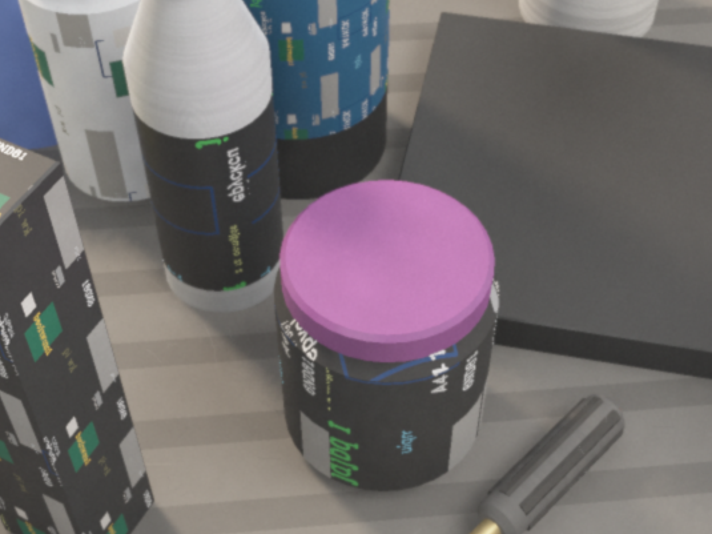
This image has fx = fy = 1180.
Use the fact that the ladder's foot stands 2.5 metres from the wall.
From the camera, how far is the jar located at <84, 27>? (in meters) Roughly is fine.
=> approximately 0.49 metres
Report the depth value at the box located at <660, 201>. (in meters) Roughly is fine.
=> approximately 0.55 metres
